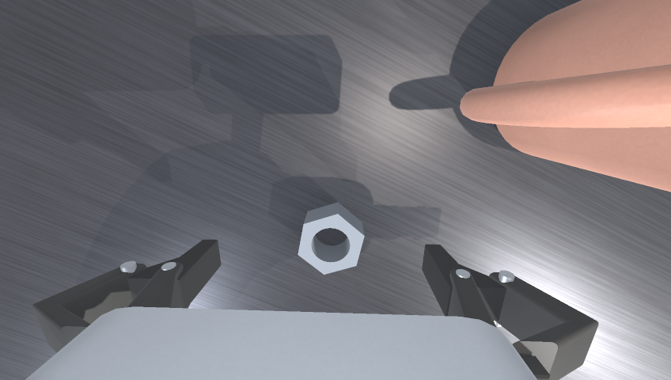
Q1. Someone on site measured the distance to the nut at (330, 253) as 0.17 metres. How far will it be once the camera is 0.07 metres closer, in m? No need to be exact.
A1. 0.1 metres.

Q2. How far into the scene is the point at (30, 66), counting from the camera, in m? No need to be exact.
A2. 0.15 metres.

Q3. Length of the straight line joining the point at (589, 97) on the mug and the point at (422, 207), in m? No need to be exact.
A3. 0.12 metres.

